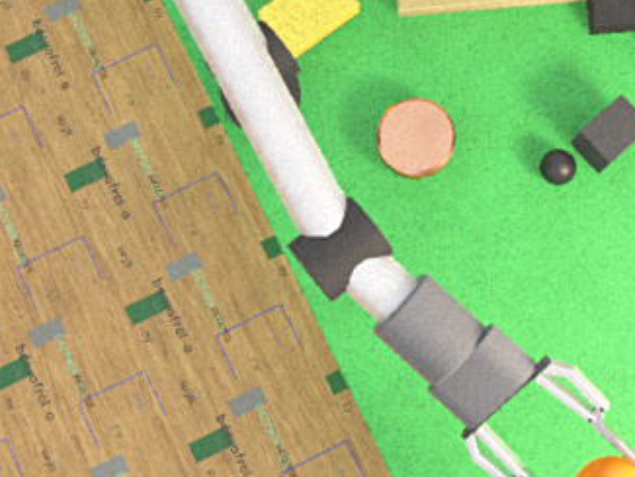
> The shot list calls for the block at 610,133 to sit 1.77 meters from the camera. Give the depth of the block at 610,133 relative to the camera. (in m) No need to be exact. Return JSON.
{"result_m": 1.36}
